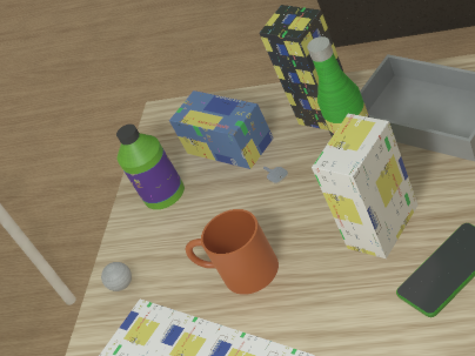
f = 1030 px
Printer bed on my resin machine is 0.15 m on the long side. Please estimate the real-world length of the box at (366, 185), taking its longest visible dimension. ~0.19 m
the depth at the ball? ~1.44 m
